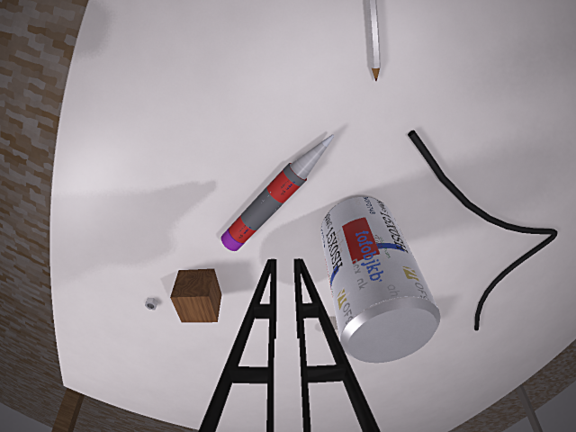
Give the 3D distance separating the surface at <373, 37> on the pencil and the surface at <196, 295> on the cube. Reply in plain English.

About 25.3 cm apart.

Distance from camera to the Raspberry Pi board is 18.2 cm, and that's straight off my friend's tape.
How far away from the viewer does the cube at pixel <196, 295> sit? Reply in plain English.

Around 28.3 cm.

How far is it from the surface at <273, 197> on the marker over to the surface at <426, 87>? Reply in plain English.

Close to 14.6 cm.

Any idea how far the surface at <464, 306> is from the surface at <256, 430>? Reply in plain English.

That's roughly 46.3 cm.

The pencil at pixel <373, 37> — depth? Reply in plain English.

Its depth is about 19.7 cm.

